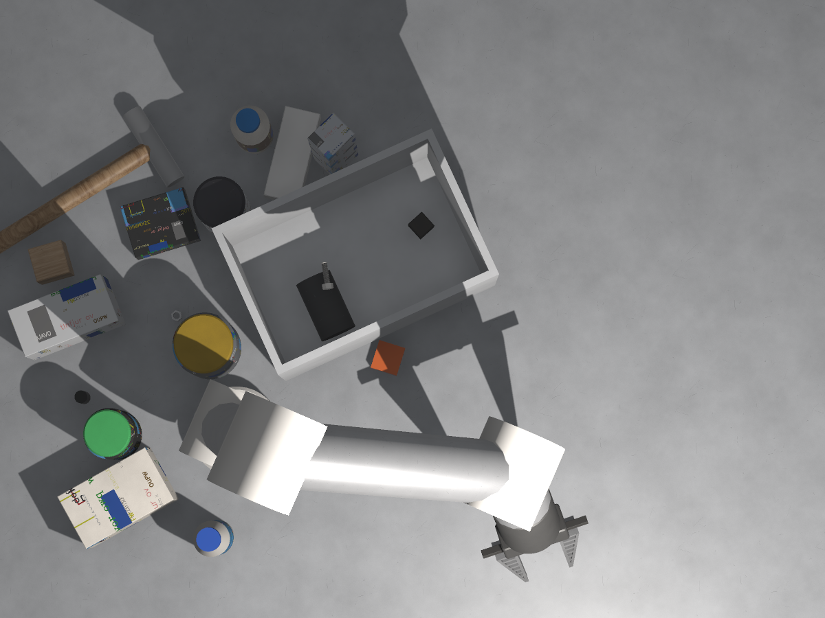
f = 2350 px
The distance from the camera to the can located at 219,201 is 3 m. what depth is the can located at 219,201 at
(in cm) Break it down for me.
Depth = 300.0 cm (as stated)
No estimate is needed, so the answer is 300.0 cm.
